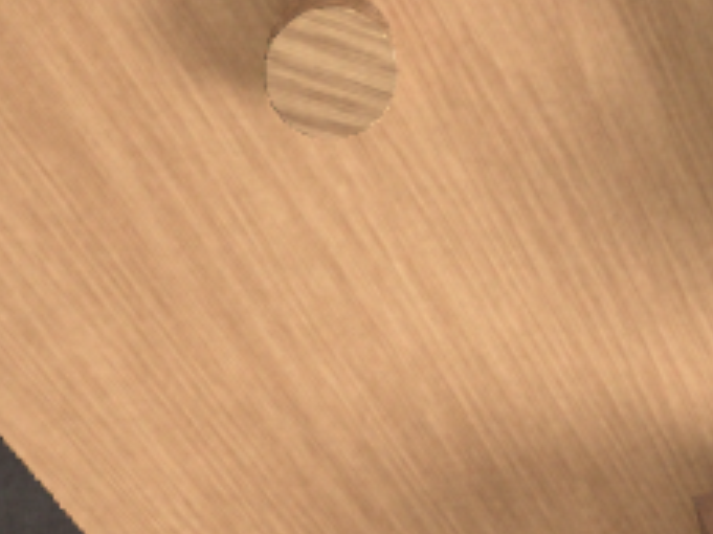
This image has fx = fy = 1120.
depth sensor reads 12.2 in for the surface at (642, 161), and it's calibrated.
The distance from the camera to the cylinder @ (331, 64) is 10.8 in.
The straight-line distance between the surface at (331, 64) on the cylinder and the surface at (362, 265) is 2.7 in.
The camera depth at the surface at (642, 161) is 12.2 in.
